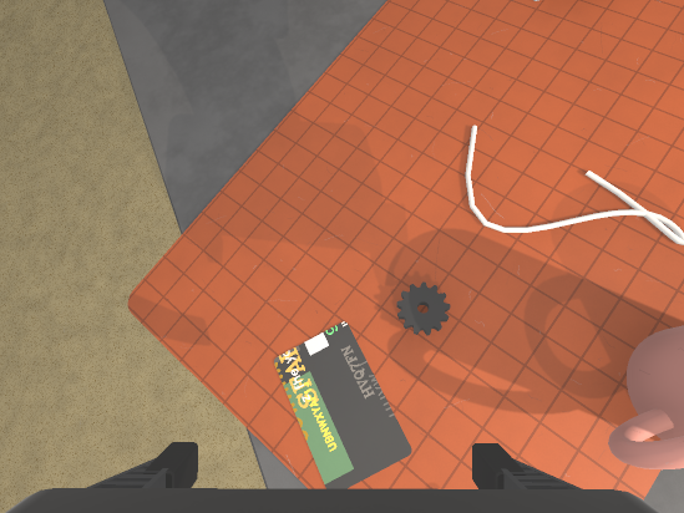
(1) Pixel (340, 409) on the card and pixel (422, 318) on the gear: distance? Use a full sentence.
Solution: The segment joining pixel (340, 409) on the card and pixel (422, 318) on the gear has a length of 7.4 cm.
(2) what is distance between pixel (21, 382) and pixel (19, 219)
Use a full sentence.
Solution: The vector from pixel (21, 382) to pixel (19, 219) has a length of 58.1 cm.
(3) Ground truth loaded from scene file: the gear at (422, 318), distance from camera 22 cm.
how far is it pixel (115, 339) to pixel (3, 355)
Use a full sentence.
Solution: A string stretched from pixel (115, 339) to pixel (3, 355) would measure 38.2 cm.
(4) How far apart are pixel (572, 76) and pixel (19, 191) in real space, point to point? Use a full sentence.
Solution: Taking depth into account, pixel (572, 76) and pixel (19, 191) are 170.5 cm apart.
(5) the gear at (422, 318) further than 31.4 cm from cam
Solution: no
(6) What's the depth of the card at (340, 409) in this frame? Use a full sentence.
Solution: Along the camera's viewing axis, the card at (340, 409) is 21.8 cm out.
